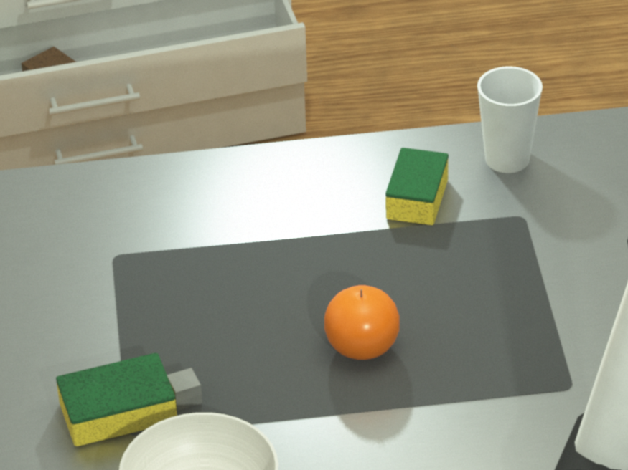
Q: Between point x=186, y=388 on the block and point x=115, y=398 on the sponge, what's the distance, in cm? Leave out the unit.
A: 7
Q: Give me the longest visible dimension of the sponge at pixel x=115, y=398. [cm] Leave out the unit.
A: 11
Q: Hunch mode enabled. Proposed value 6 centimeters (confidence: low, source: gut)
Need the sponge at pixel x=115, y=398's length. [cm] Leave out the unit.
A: 11
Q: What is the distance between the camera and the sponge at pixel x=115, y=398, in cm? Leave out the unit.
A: 244
